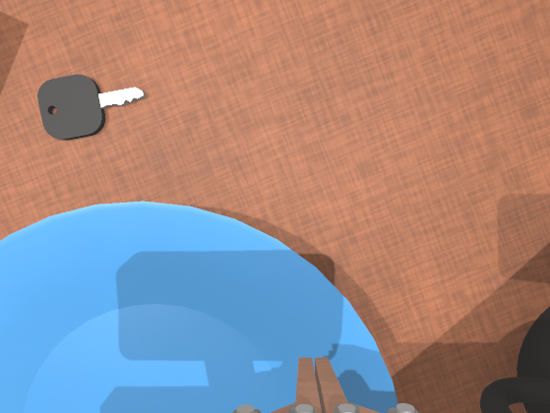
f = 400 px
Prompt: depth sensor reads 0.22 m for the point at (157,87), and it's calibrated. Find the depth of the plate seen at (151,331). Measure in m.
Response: It's 0.219 m away.

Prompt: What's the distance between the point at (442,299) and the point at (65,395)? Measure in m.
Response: 0.212 m

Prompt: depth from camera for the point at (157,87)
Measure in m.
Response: The camera is 0.22 m from the point at (157,87).

